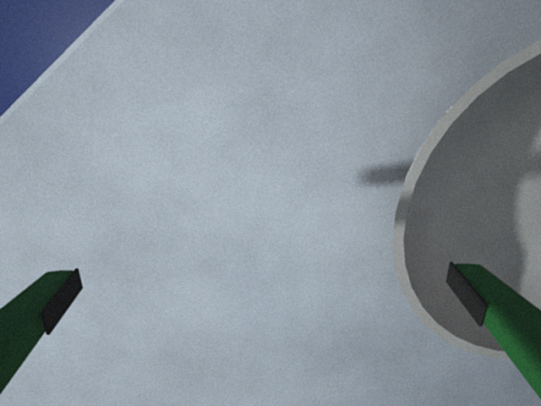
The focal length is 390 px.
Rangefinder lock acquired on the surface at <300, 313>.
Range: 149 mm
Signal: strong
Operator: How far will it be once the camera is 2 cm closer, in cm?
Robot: 12.9 cm
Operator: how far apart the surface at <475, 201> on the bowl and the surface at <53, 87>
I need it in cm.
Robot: 13.7 cm
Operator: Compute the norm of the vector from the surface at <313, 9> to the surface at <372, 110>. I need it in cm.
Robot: 3.4 cm
